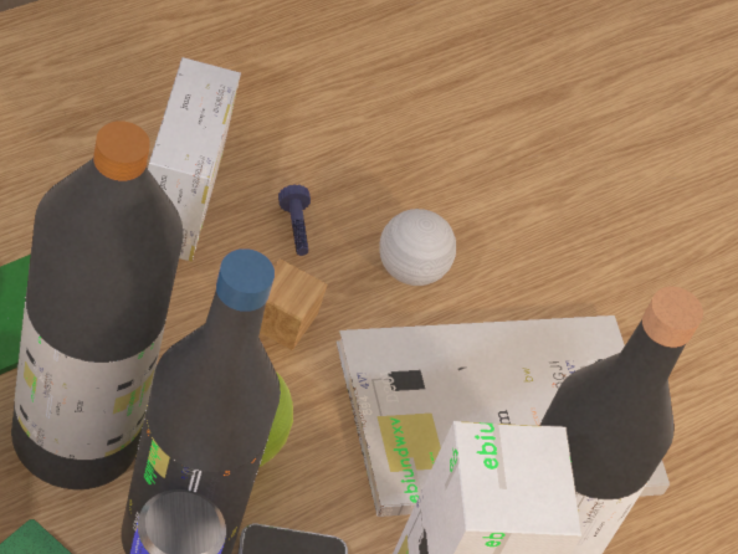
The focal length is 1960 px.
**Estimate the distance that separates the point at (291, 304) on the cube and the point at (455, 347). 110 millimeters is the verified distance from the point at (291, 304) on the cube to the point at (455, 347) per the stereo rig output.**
110 millimeters

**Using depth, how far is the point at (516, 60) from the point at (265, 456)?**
414 millimeters

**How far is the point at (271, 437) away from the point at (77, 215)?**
220 millimeters

